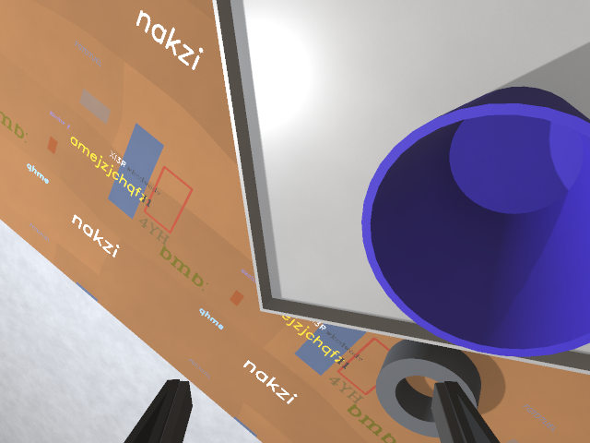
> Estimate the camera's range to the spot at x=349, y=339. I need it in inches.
11.9 inches or so.
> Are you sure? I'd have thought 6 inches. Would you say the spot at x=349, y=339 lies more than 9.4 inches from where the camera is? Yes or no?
Yes.
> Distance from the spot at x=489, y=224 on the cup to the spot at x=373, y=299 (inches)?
Around 3.3 inches, point to point.
